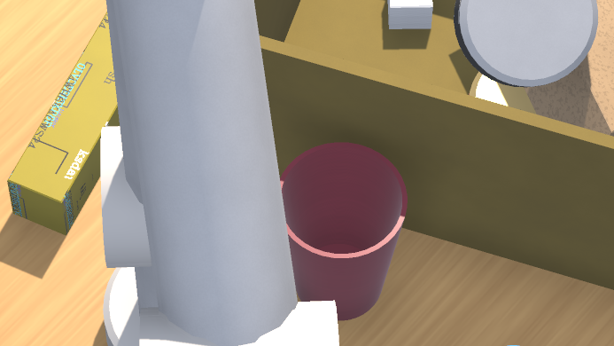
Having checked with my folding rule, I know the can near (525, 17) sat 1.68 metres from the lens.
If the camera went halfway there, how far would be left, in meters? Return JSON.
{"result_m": 0.84}
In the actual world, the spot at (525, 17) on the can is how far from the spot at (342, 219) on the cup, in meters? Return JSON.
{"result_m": 0.18}
